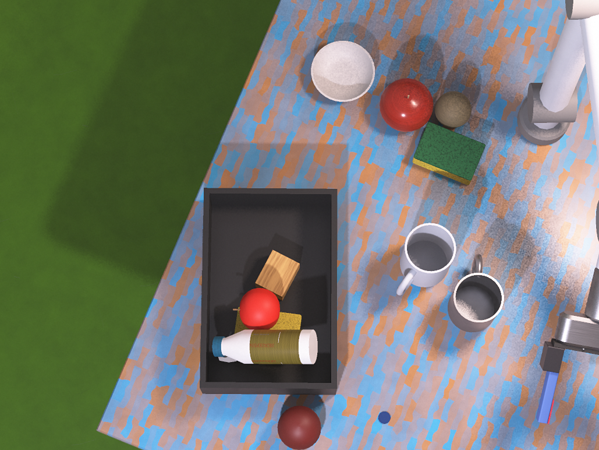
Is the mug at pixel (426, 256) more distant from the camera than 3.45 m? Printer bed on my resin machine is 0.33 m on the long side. No.
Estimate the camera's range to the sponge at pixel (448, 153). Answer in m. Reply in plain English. The sponge at pixel (448, 153) sits 2.42 m from the camera.
